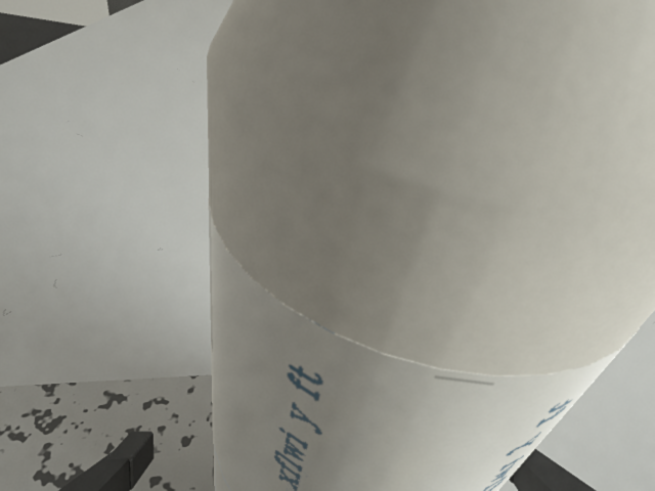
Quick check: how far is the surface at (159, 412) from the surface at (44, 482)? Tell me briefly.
I'd say 1.4 inches.

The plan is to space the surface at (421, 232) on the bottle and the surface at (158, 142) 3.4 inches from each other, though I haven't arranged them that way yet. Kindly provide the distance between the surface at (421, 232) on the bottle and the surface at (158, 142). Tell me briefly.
I'd say 12.5 inches.

